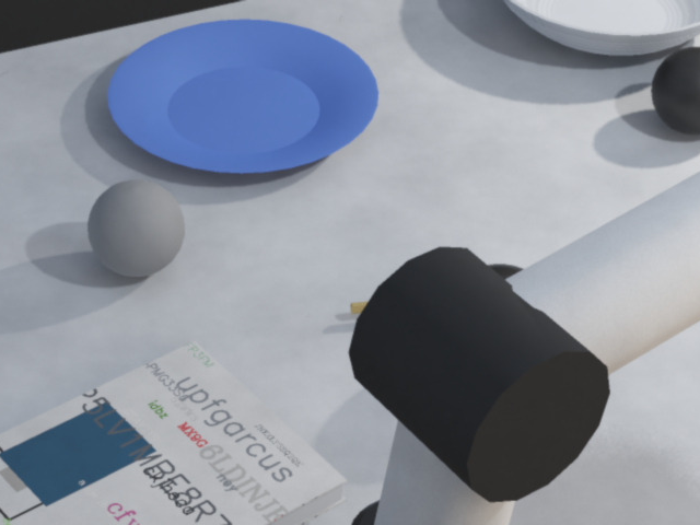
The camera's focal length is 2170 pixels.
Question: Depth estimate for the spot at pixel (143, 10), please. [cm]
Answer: 173.2

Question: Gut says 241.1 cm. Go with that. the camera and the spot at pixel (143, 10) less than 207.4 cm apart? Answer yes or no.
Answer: yes

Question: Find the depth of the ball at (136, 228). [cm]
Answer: 124

